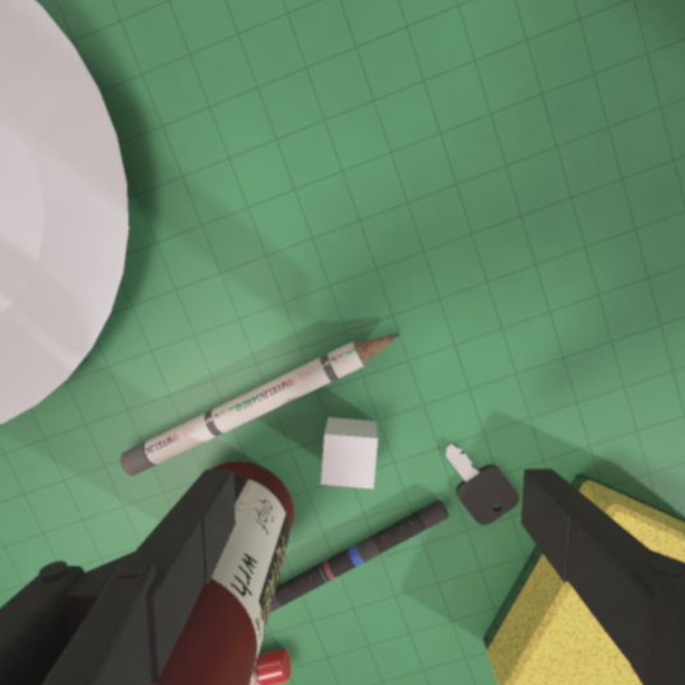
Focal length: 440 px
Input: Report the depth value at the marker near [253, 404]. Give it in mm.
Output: 182 millimeters.
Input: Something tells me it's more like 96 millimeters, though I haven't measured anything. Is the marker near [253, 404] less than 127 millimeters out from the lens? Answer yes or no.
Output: No.
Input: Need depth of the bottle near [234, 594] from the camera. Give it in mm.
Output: 126 millimeters.
